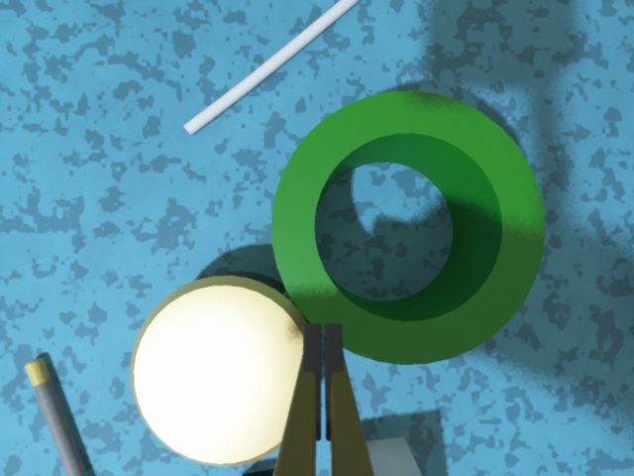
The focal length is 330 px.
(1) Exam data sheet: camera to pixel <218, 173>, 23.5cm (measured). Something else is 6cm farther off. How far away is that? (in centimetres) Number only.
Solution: 29.5
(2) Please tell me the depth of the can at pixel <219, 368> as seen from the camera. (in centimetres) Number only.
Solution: 18.8
